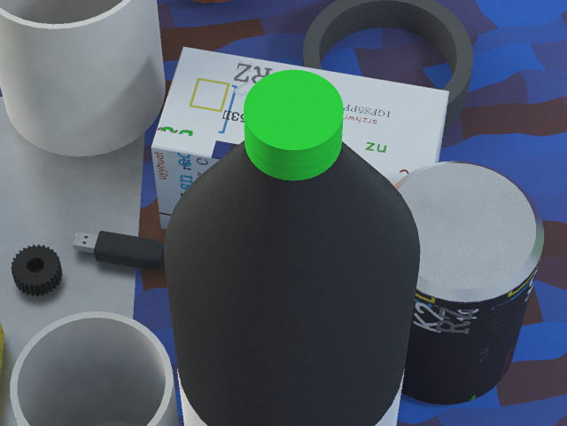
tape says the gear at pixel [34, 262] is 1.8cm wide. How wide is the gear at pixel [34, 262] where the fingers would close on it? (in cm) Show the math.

True size = 1.8 cm (given)
So the width is 1.8 cm.
